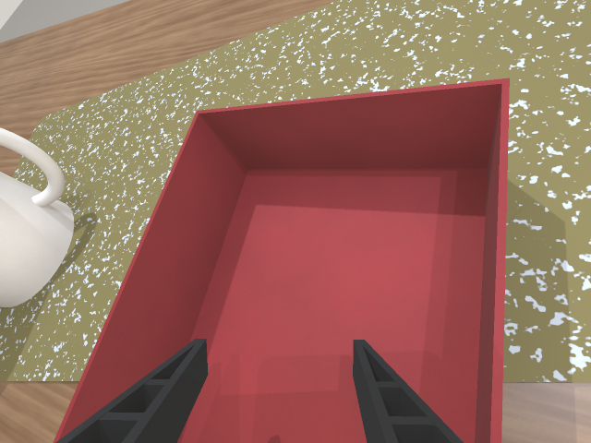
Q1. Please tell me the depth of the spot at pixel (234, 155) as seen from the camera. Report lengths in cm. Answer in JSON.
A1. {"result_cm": 19.7}

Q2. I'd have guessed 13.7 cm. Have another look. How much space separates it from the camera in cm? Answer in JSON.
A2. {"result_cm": 19.7}

